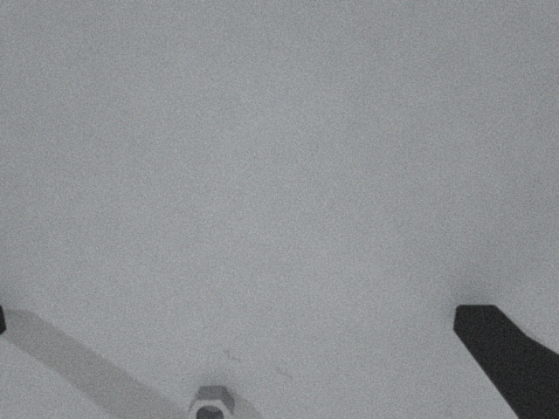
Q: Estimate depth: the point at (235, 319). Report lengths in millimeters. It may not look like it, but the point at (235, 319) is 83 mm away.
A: 83 mm
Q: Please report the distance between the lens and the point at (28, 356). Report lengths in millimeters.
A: 86 mm
